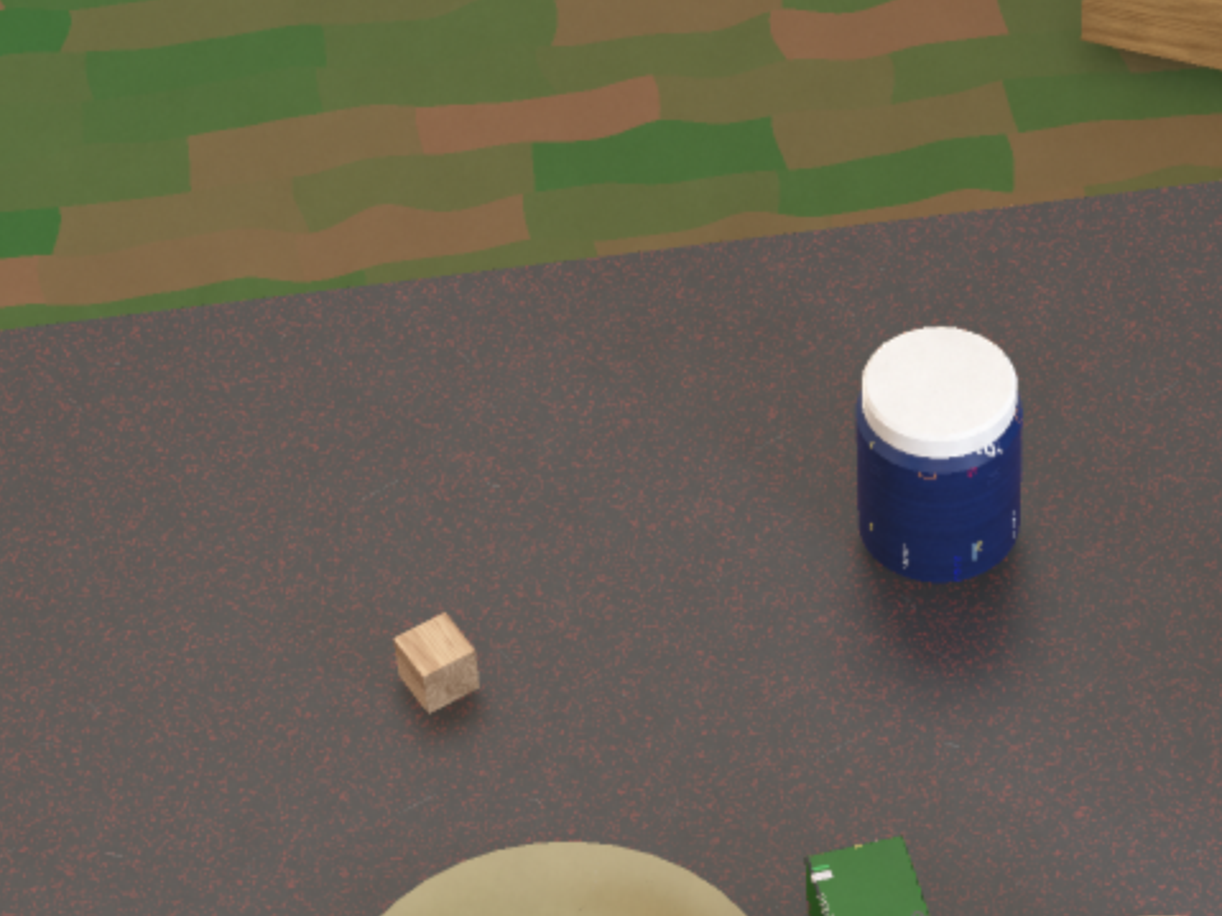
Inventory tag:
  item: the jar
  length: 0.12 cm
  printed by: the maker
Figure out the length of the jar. That 0.12 cm doesn't fit this picture. I'd estimate 0.12 m.
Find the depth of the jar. About 1.97 m
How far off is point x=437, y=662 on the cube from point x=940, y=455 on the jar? About 0.24 m
